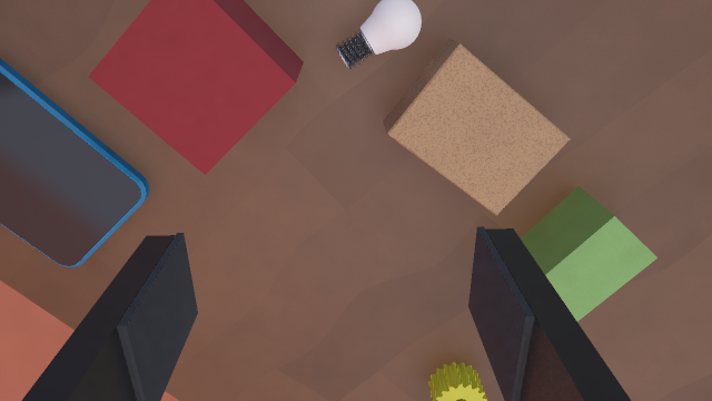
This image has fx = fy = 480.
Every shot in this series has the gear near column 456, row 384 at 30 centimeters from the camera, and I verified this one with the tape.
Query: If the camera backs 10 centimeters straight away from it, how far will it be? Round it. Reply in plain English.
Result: Going by the figure you gave, it's 40 centimeters.
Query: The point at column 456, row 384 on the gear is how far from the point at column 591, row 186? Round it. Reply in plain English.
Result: Straight line: 14 centimeters.
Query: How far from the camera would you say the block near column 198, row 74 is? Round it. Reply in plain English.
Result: The depth is 18 centimeters.
